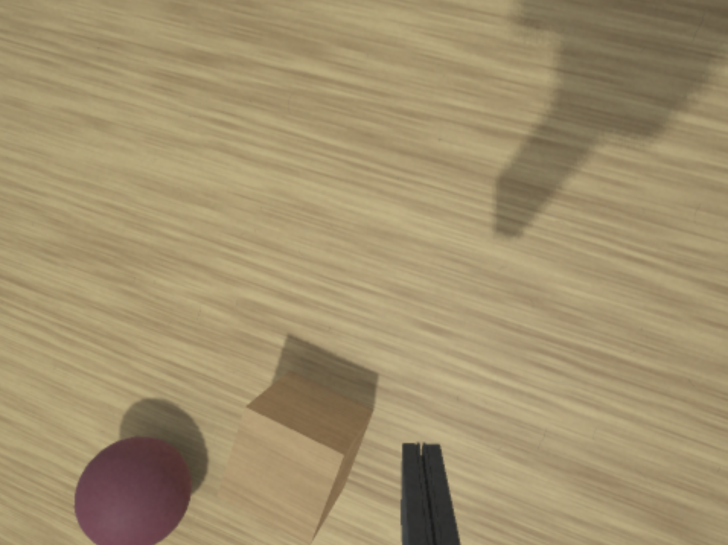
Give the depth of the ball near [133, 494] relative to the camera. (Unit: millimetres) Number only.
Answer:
270
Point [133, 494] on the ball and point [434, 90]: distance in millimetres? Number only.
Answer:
236
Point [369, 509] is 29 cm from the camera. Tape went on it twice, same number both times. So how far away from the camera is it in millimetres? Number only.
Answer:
290
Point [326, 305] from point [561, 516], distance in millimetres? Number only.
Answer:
150
